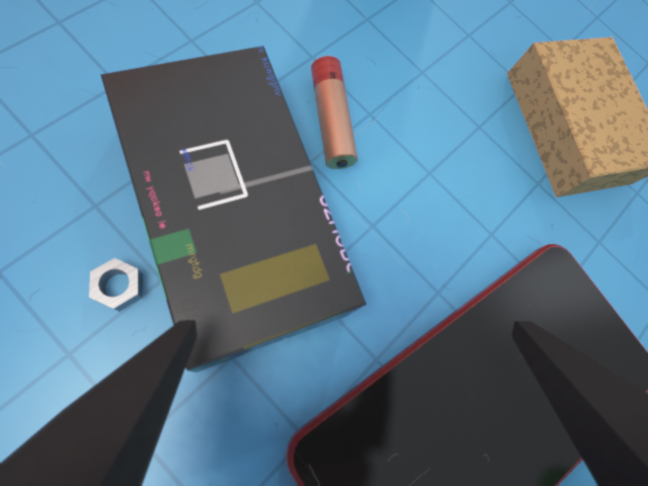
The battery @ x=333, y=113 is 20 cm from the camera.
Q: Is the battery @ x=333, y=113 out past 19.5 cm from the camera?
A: yes
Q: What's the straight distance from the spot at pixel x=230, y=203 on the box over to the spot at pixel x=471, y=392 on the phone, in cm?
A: Straight line: 12.4 cm.
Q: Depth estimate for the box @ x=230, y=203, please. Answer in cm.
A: Depth: 15.8 cm.
